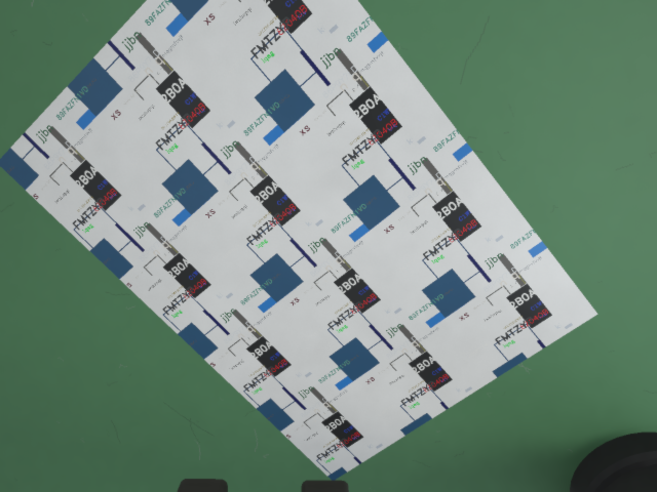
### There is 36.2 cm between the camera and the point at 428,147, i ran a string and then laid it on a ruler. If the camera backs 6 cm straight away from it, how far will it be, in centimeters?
Going by the figure you gave, it's 42.2 cm.

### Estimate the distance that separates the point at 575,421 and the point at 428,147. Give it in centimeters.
The point at 575,421 and the point at 428,147 are 26.9 cm apart.

